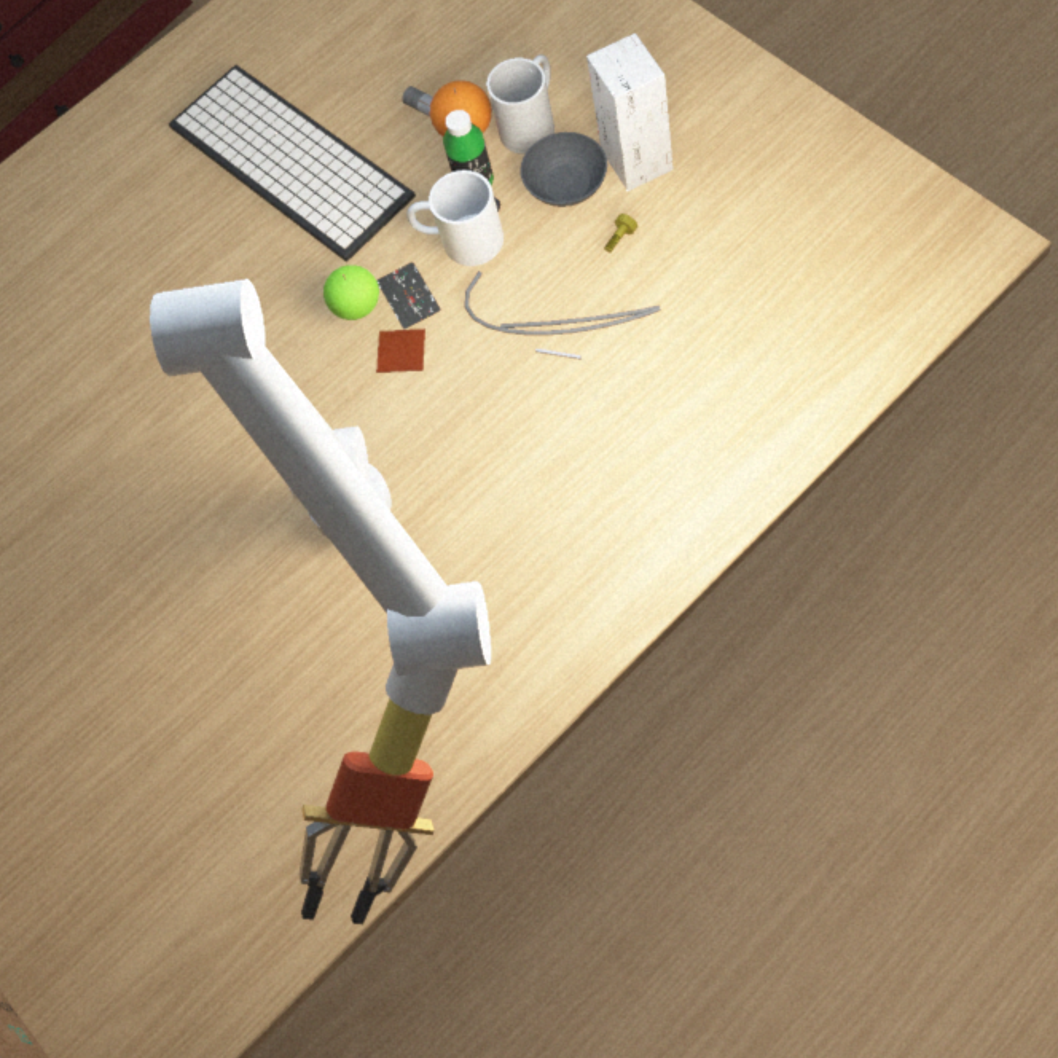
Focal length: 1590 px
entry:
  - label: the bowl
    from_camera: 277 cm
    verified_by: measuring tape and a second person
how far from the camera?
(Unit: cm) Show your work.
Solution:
Depth ≈ 277.0 cm (given)
There's nothing to calculate: the depth is 277.0 cm.
